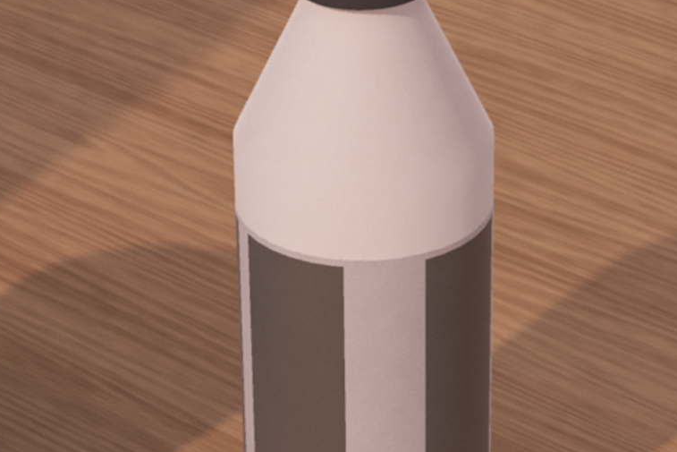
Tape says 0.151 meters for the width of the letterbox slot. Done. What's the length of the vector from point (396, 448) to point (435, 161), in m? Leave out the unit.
0.069

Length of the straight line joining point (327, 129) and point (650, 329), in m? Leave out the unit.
0.194

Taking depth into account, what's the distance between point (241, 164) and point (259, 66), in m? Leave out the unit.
0.296

